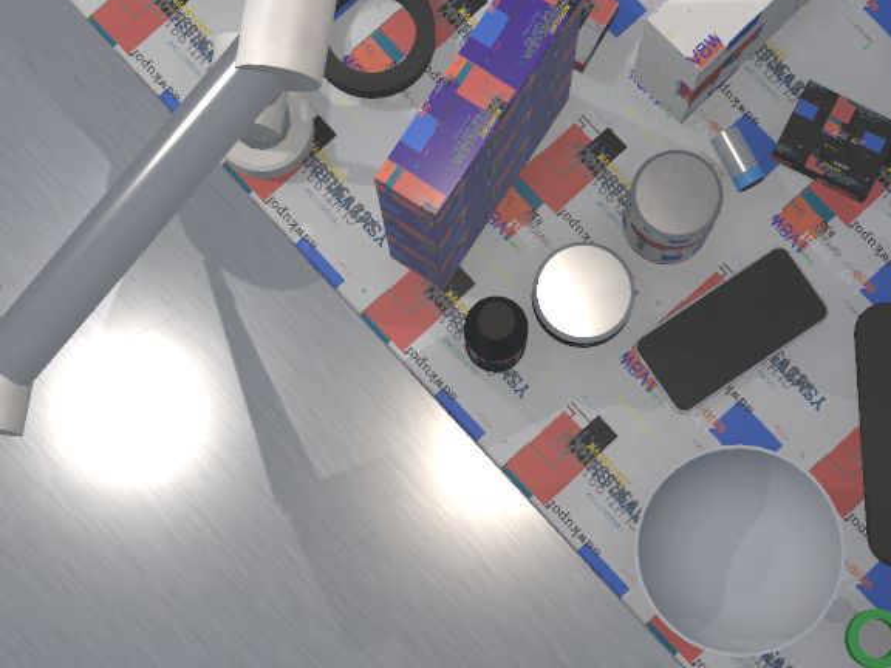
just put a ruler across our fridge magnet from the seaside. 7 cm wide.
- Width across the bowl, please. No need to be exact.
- Around 17 cm.
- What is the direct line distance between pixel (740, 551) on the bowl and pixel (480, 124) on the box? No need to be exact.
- Around 46 cm.
